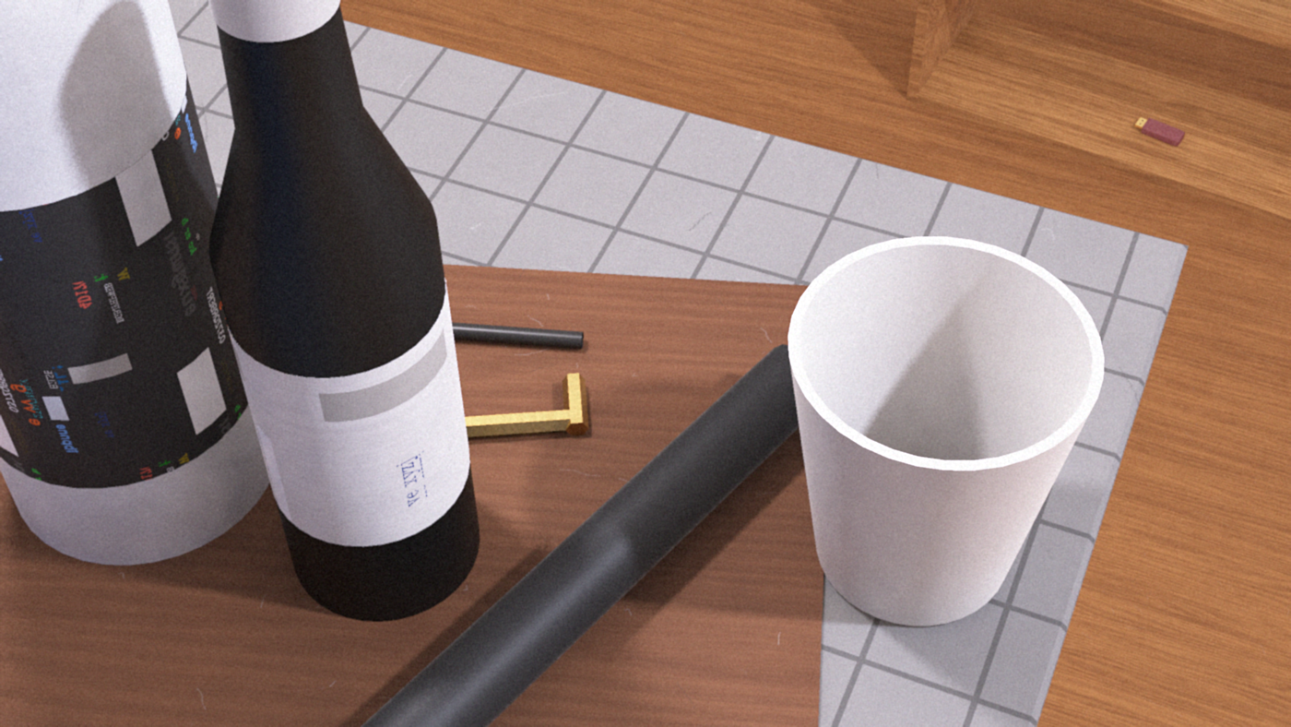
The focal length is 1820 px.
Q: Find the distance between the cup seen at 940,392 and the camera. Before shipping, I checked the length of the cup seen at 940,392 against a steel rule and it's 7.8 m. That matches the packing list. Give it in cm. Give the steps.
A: 7.8 m can't be right, so I'll go by the picture.
Real size: about 11.5 cm
Endpoints: (829, 581), (999, 248)
Size in the image = sqrt((999 - 829)^2 + (581 - 248)^2) = 374 px
Distance = focal length * real size / size in the image = 1820 * 11.5 / 374 = 56.0 cm
